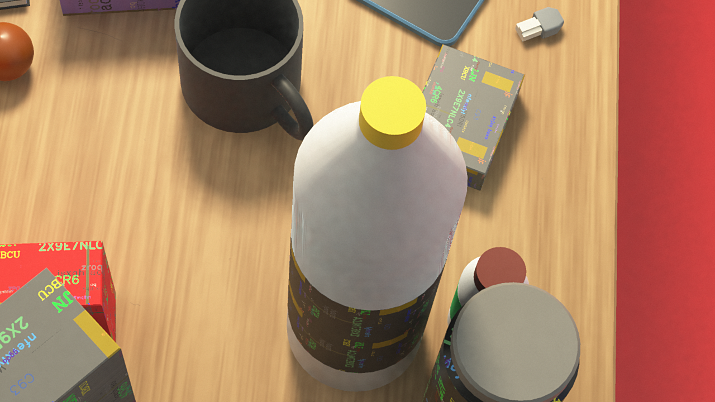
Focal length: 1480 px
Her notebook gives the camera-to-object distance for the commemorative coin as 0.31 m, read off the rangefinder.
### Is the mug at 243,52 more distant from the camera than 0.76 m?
Yes

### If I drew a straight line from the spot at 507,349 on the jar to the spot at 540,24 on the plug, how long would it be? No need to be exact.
0.32 m

